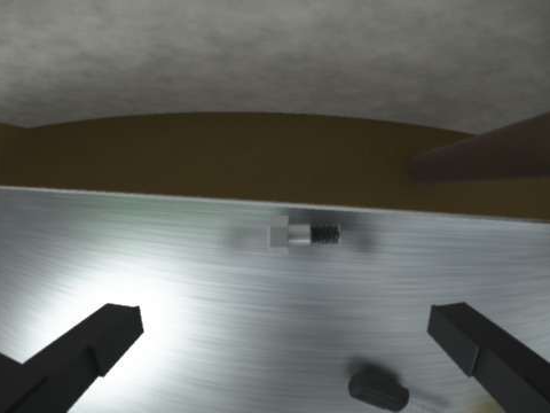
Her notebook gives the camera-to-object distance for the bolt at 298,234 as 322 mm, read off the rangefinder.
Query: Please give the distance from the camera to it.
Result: 322 mm
